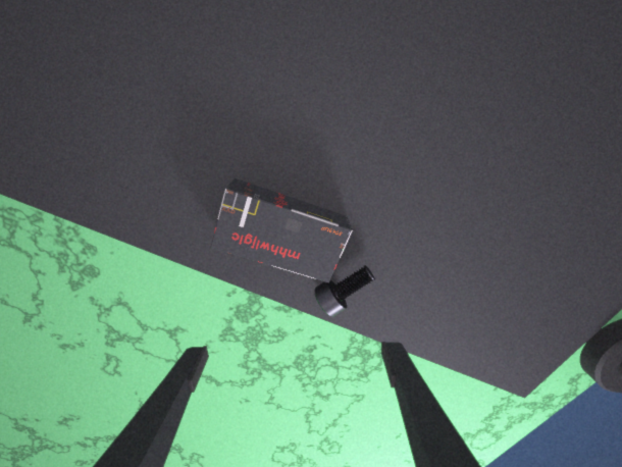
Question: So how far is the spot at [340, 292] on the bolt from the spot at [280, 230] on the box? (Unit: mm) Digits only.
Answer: 80

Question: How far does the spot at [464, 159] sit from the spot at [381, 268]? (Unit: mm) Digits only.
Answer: 115

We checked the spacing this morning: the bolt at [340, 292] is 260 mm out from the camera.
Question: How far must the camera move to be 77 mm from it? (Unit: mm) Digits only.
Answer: 183

